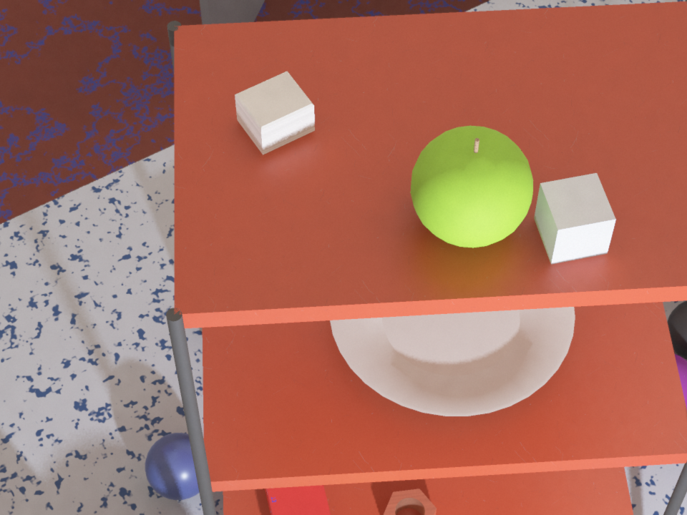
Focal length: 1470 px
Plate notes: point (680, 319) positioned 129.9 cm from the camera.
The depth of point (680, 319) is 129.9 cm.
